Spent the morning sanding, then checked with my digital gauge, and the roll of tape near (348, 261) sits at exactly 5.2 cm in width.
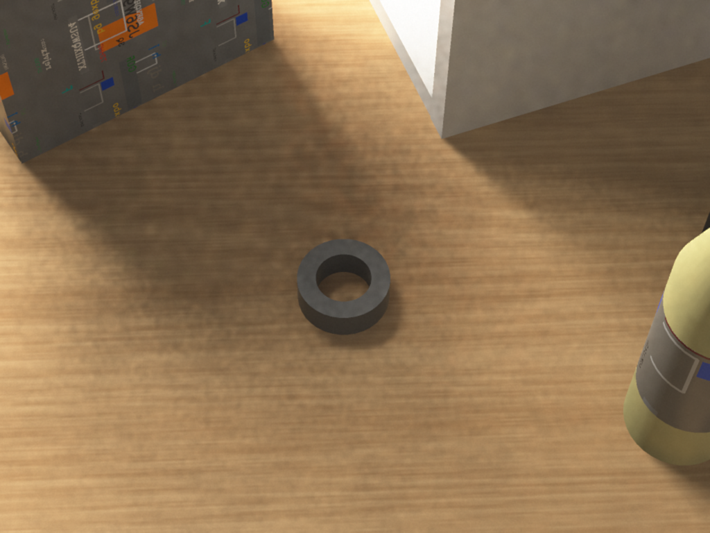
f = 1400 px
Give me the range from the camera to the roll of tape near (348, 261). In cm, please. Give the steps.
Actual size = 5.2 cm, as given
Endpoints: (297, 286), (390, 286)
Size in pixels = 390 − 297 = 93 px
Depth = focal length × actual size / size in pixels = 1400 × 5.2 / 93 = 78.3 cm
